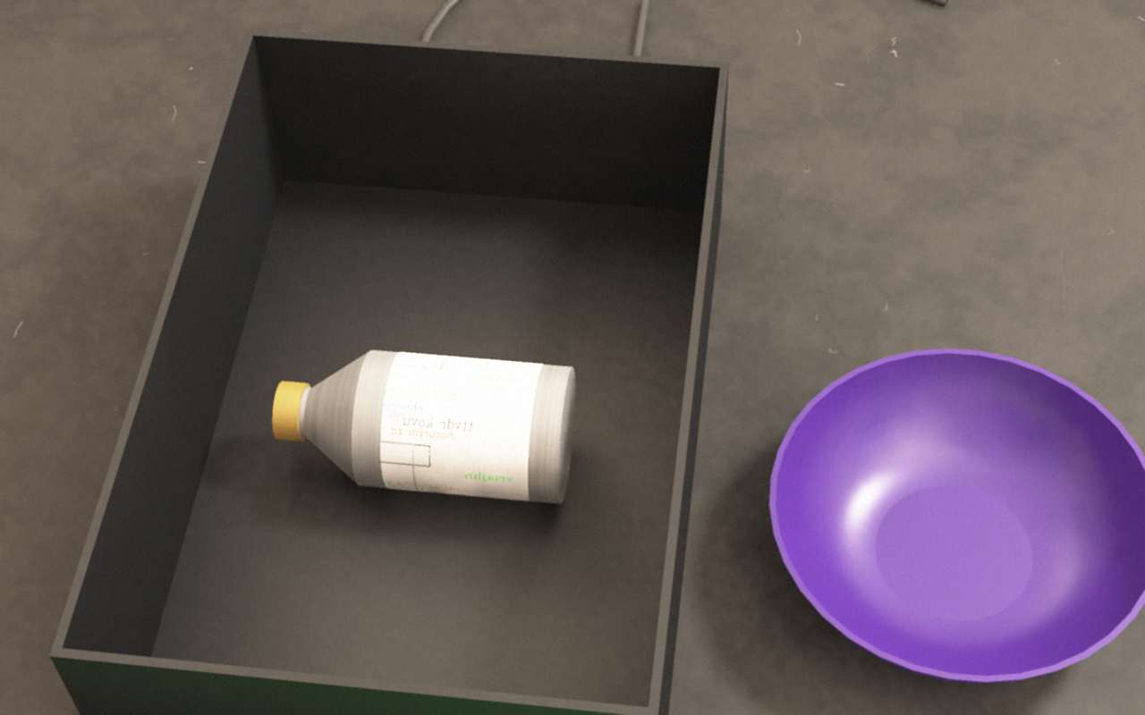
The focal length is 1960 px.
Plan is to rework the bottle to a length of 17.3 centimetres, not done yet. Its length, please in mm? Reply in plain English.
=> Estimated 152 mm.
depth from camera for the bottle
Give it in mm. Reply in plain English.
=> It's roughly 964 mm from the lens.
